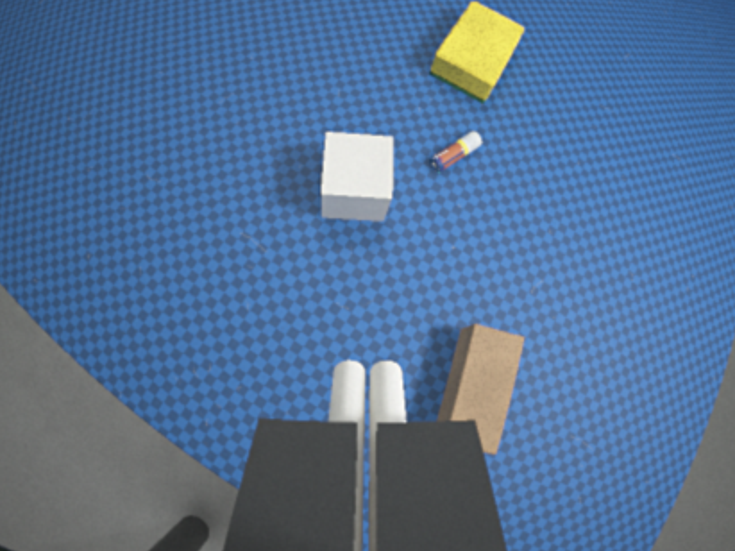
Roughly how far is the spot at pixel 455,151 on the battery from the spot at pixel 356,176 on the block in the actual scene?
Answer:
10.3 cm
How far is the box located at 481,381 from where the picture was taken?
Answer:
31.6 cm
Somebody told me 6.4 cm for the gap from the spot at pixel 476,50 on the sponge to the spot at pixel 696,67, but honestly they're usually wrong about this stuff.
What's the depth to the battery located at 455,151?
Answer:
37.8 cm
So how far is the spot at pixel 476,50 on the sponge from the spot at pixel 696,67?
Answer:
35.5 cm
